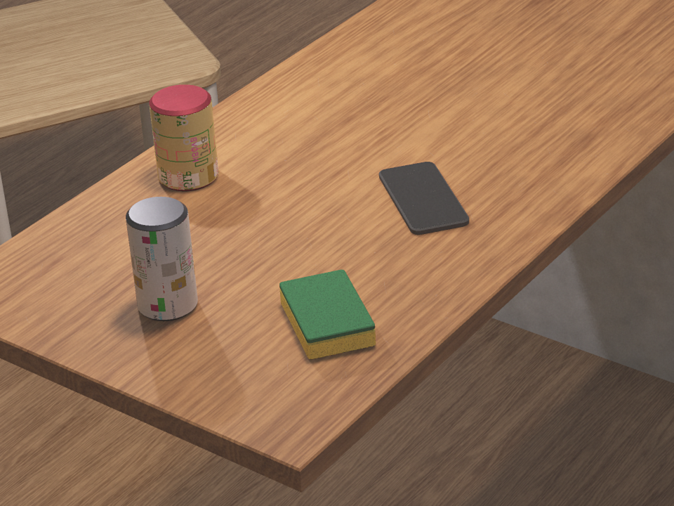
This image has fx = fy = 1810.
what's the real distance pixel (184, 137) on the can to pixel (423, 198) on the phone 0.29 metres
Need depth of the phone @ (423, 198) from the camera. 2.12 metres
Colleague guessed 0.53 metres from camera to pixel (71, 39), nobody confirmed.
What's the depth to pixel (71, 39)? 3.1 metres
